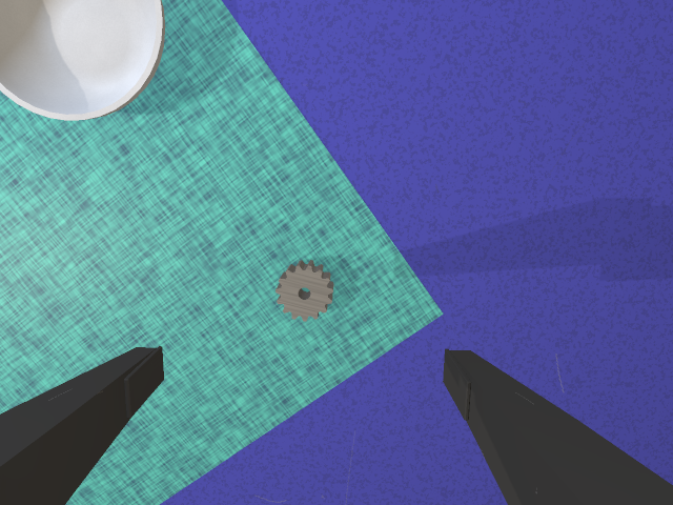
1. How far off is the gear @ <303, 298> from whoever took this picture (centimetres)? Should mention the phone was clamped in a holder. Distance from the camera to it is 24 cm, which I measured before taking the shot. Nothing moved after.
24 cm
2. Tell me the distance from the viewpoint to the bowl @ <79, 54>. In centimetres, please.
22.9 cm
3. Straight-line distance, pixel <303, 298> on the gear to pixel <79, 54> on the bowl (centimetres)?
18.4 cm
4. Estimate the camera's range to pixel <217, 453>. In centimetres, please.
27.3 cm
